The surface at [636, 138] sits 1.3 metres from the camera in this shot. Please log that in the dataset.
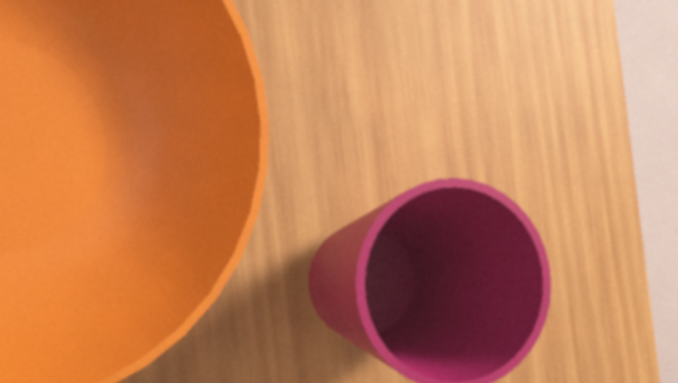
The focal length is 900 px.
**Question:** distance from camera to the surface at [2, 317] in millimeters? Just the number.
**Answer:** 356

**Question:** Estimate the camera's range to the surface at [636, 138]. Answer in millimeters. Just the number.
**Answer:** 1300

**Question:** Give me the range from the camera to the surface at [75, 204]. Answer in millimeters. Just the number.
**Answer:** 379

